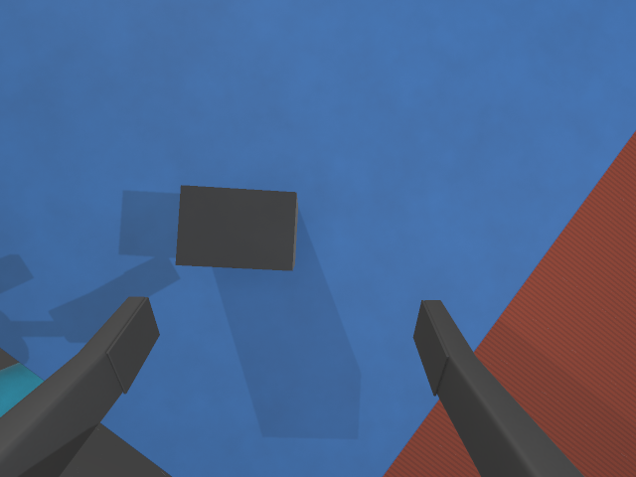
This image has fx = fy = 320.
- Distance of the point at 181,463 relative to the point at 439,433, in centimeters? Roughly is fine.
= 114
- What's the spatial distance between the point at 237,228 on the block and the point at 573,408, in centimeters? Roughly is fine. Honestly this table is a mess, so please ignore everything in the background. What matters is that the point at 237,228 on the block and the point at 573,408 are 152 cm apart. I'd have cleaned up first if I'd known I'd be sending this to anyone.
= 152
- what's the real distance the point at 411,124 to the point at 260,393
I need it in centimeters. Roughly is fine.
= 29
